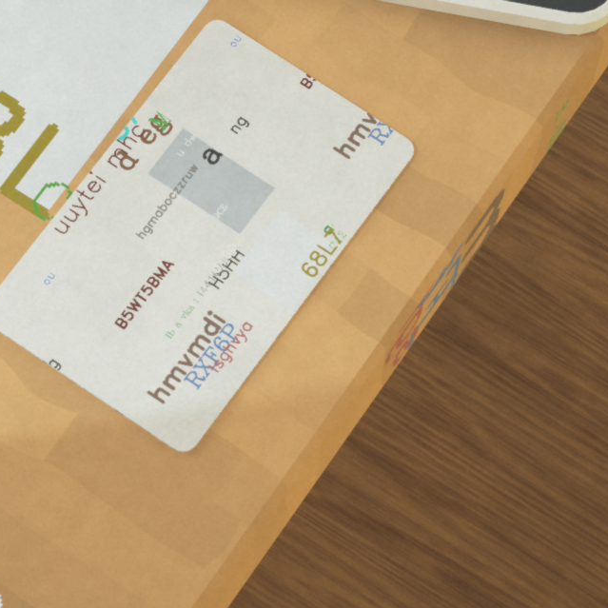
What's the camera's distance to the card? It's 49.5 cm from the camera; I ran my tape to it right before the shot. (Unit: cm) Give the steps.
Distance from the camera ≈ 49.5 cm (as stated)
Answer: 49.5 cm
